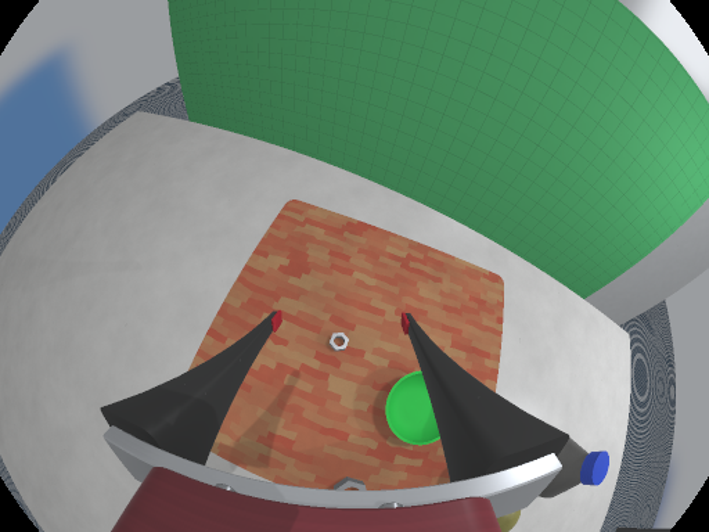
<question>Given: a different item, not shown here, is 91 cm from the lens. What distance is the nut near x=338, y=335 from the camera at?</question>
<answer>28.3 cm</answer>
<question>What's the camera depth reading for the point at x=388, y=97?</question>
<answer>47.6 cm</answer>
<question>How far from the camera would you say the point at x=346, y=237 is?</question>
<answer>36.5 cm</answer>
